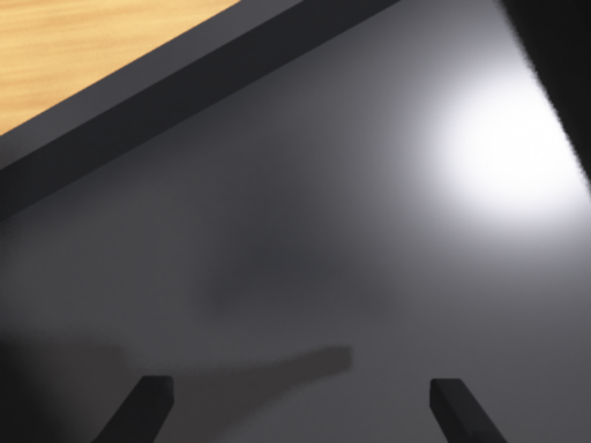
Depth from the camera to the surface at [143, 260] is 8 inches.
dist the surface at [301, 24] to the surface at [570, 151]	5 inches
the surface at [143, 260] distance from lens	8 inches
